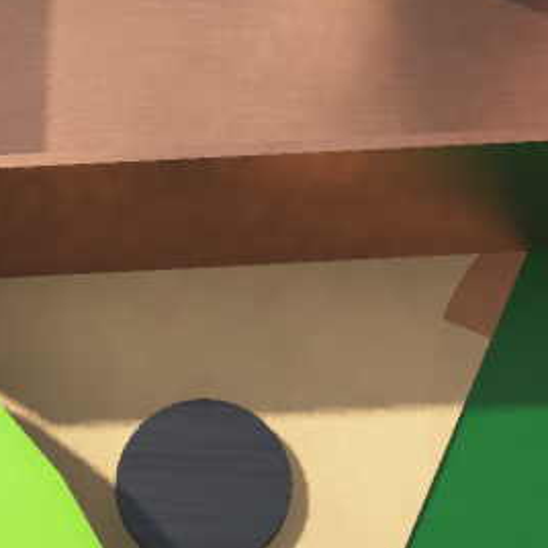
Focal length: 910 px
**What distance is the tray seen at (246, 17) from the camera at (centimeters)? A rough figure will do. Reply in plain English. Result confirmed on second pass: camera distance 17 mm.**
Roughly 17 centimeters. The 17 mm figure must have the wrong number or unit.

